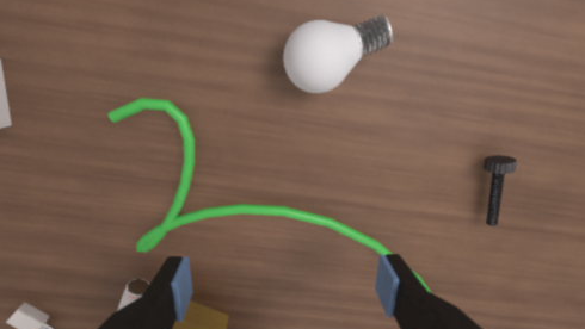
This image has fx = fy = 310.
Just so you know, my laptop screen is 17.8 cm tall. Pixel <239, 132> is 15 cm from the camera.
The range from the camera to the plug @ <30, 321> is 17 cm.
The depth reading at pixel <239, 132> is 15 cm.
